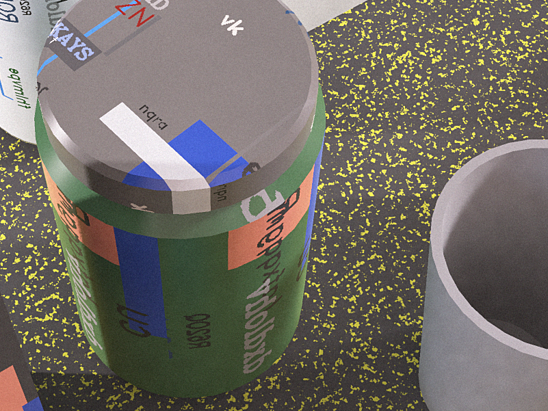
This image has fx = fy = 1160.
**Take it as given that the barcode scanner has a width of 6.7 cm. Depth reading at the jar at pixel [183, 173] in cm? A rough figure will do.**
~28 cm

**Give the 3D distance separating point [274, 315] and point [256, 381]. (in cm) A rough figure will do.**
~5 cm

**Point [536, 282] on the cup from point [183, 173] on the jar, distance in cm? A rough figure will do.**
~15 cm

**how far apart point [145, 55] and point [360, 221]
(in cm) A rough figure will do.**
~15 cm

